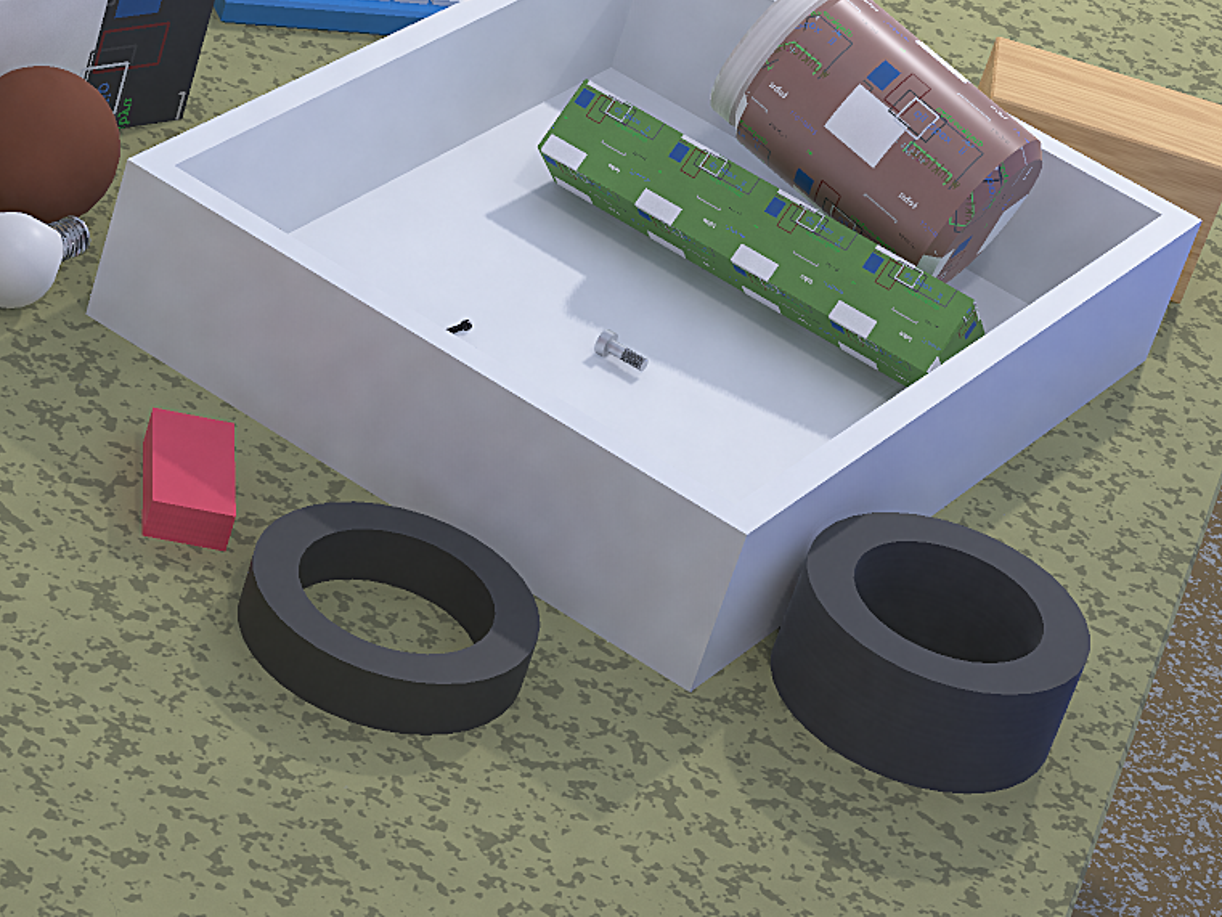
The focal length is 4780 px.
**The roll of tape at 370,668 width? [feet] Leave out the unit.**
0.4

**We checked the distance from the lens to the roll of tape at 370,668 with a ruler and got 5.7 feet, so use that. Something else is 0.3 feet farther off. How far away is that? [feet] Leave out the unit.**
6

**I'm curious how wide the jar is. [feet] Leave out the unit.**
0.3

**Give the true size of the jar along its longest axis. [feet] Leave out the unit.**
0.5

